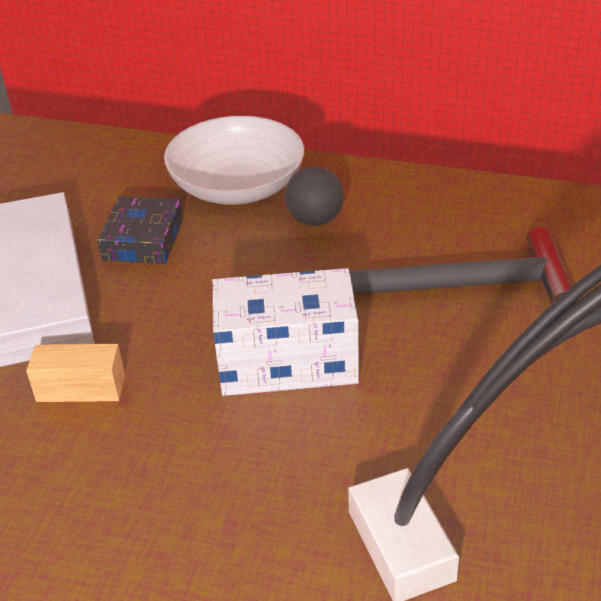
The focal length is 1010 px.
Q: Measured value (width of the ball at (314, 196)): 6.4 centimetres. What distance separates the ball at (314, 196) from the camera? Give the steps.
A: Real size ≈ 6.4 cm (given)
Opposite edges: (285, 196), (343, 196)
Size in pixels = 343 - 285 = 58 px
Depth = focal length × real size / size in pixels = 1010 × 6.4 / 58 = 111.4 cm
